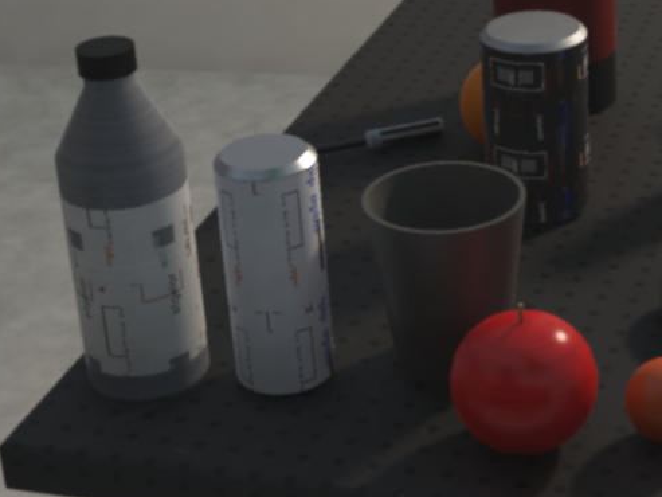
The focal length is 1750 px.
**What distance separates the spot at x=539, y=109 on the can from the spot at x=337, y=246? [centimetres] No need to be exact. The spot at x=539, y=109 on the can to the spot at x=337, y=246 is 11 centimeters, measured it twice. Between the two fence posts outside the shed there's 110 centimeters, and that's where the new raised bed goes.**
11

